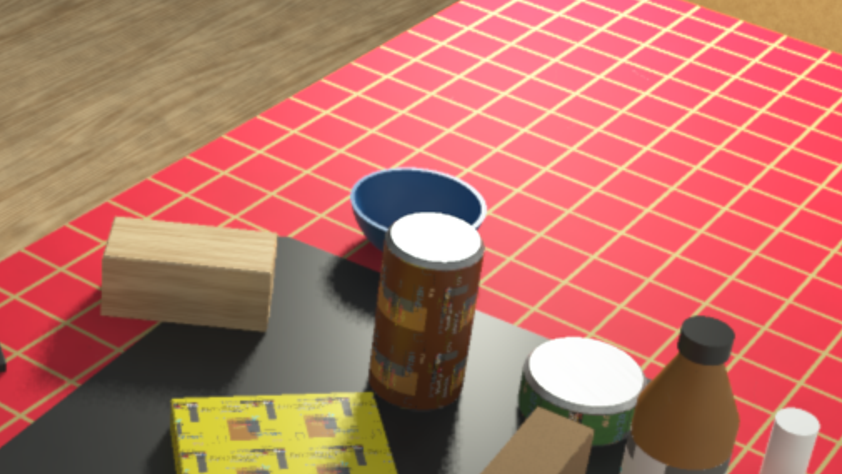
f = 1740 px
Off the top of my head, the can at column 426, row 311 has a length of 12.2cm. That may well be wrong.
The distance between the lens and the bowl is 138.5cm.
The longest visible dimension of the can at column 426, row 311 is 13.2cm.
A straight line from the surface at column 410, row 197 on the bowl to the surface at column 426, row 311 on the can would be 26.6cm long.
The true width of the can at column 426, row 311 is 6.4cm.
